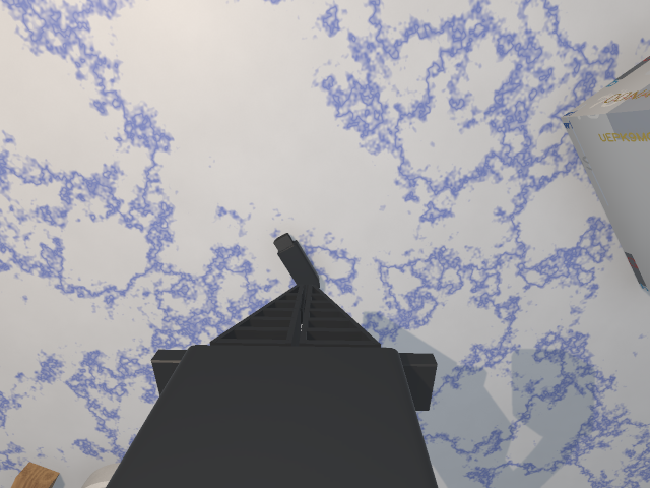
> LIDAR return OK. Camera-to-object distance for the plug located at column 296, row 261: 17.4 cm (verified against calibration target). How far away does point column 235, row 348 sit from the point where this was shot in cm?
7.3
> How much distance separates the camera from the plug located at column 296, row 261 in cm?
17.4
